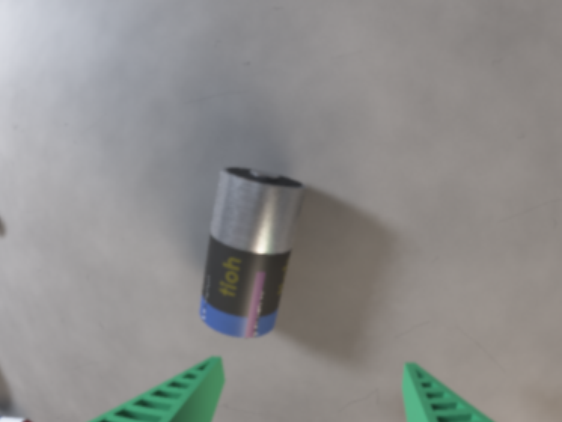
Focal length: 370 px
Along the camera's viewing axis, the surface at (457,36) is 131 millimeters out.
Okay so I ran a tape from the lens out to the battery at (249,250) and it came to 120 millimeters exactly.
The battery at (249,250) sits 120 millimeters from the camera.
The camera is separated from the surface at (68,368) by 193 millimeters.
